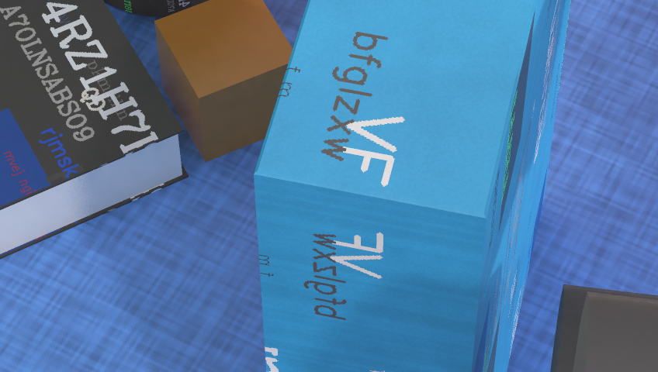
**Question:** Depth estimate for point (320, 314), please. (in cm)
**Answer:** The distance from the camera to point (320, 314) is 54.6cm.

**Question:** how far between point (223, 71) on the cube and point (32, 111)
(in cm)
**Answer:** The 3D distance between point (223, 71) on the cube and point (32, 111) comes to 7.6cm.

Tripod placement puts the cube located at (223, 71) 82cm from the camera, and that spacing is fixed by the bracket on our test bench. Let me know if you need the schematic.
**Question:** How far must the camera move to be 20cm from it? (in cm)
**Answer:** That would be 62cm.

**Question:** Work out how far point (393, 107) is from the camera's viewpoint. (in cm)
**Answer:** Along the camera's viewing axis, point (393, 107) is 51.2cm out.

